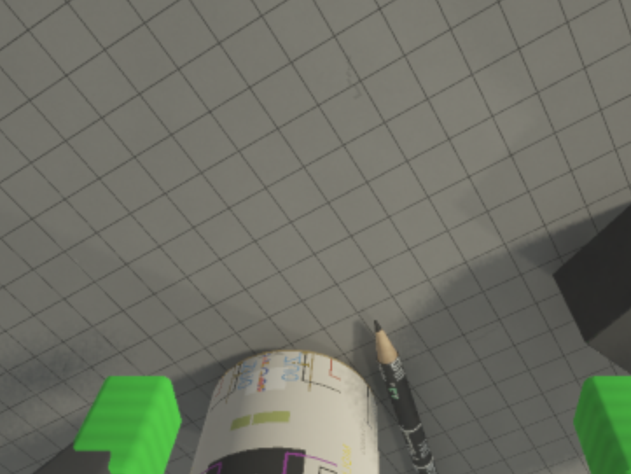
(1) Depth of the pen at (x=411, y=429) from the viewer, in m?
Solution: Around 0.191 metres.
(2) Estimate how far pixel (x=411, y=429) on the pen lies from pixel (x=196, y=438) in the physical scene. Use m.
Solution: They're about 0.074 metres apart.
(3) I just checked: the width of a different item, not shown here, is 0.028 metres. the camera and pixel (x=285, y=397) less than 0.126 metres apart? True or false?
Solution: False.
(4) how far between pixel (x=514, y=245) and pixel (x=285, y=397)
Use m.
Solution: Somewhere around 0.076 metres.
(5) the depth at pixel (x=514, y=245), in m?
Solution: Somewhere near 0.162 metres.
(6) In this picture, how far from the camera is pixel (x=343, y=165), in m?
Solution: I'd say 0.153 metres.
